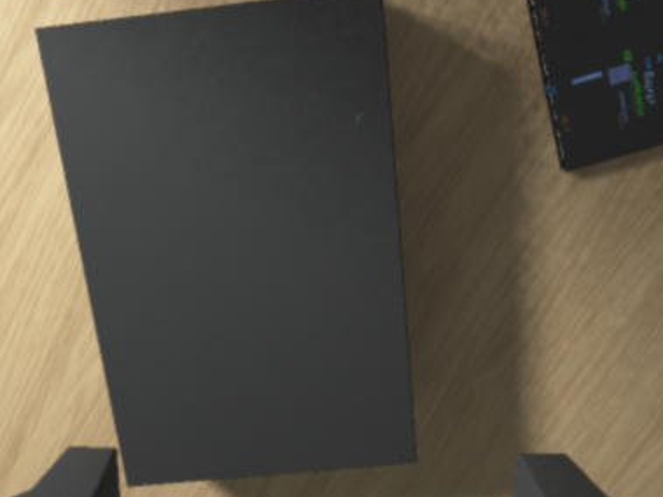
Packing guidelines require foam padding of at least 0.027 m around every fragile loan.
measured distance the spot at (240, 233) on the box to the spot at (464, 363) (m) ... 0.154
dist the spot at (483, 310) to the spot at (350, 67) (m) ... 0.158
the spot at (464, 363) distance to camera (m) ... 0.41
